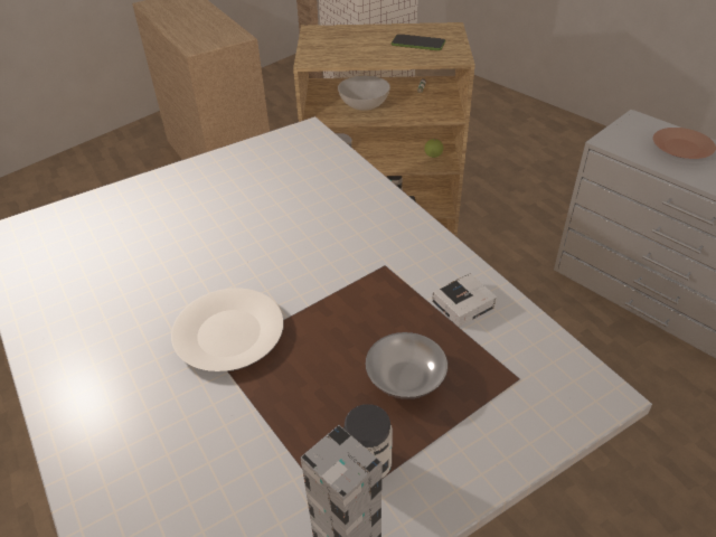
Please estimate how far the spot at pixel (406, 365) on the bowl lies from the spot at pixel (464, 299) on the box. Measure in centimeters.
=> 17.1cm
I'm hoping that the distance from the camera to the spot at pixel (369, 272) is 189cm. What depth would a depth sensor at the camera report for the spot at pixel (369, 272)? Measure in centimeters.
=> 123.7cm
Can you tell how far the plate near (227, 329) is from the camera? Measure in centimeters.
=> 112.9cm
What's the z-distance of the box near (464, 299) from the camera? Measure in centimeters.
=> 113.9cm
